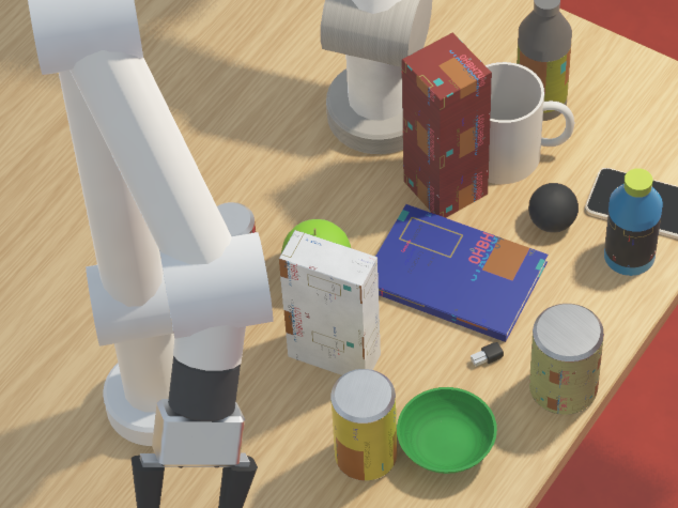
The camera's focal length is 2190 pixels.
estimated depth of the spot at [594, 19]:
12.8 feet
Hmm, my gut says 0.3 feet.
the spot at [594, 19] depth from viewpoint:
12.8 feet
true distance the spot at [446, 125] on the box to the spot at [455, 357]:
0.8 feet
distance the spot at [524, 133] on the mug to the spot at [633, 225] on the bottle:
0.6 feet
